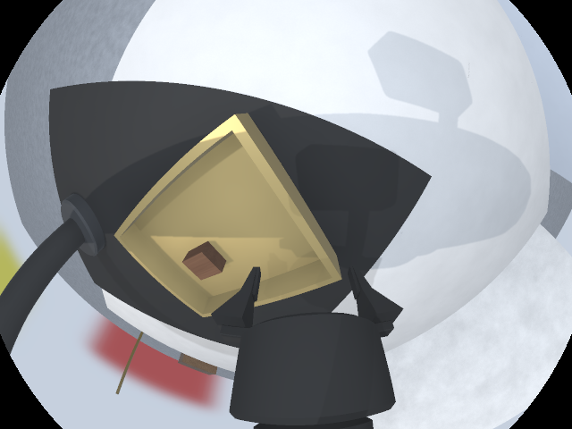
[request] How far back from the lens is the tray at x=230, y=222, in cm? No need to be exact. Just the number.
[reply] 14
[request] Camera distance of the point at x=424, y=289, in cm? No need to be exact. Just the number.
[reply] 19
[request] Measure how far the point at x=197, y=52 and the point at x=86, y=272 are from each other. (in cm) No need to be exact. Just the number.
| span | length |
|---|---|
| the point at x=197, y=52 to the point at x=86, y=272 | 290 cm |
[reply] 290
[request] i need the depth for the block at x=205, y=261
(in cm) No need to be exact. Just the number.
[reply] 15
